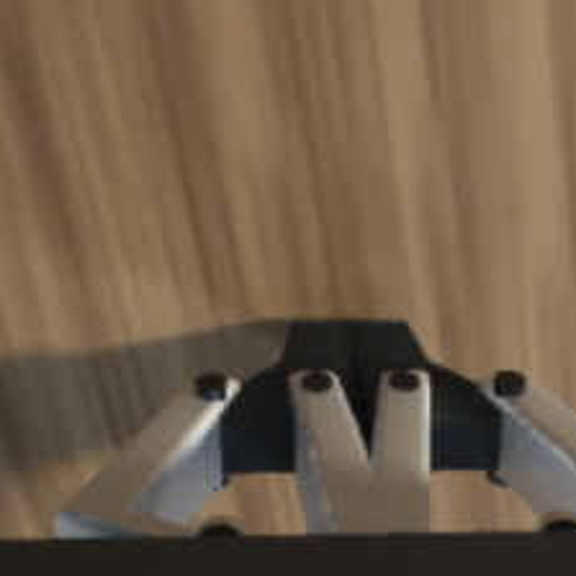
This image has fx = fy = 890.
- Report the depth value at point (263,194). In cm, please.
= 14.2
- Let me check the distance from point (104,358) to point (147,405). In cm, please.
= 1.2
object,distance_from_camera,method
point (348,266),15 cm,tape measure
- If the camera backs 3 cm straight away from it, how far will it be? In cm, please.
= 18
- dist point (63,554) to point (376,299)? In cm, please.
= 7.9
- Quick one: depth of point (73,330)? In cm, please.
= 15.5
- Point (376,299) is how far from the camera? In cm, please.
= 15.3
